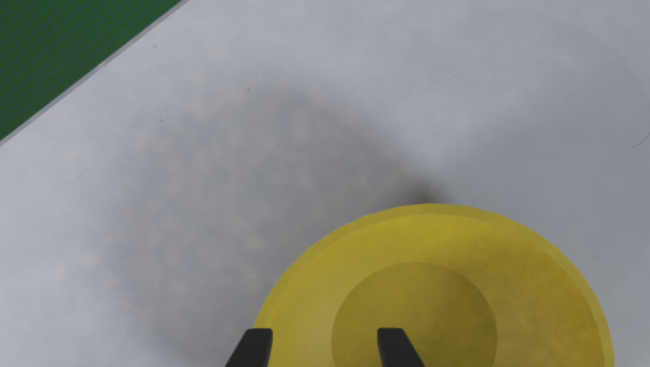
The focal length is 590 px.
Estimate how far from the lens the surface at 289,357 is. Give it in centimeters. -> 19.3 centimetres
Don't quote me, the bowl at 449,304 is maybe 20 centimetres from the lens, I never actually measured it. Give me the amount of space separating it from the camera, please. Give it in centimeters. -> 20.2 centimetres
